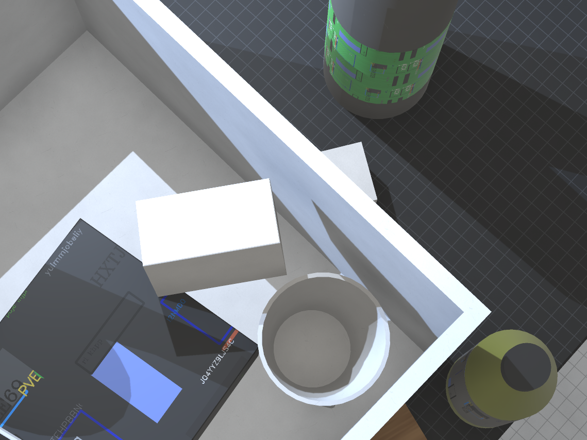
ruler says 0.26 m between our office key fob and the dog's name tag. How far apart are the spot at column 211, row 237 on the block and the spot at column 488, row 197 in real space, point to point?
0.28 m
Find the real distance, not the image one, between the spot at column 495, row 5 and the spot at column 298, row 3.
0.16 m
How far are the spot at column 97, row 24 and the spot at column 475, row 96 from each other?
0.31 m
